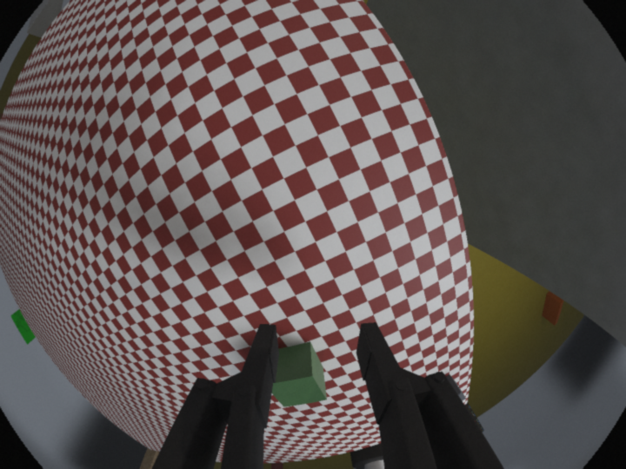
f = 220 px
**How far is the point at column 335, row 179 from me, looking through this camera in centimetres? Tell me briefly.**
The depth is 13.3 cm.

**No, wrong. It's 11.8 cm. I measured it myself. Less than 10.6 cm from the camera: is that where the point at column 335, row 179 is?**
No

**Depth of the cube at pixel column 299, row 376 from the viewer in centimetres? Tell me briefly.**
It's 11.9 cm away.

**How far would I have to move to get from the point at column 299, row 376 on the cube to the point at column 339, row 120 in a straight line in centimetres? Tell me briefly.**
15.3 cm

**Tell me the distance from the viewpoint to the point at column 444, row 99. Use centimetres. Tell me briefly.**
The depth is 39.3 cm.

